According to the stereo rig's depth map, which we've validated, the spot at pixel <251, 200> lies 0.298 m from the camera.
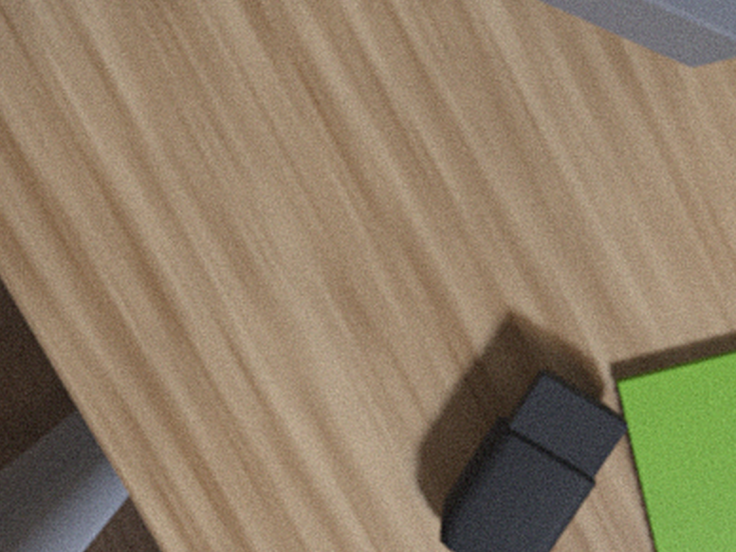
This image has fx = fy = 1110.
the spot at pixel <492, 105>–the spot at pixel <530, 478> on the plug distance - 0.098 m
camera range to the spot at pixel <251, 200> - 0.298 m
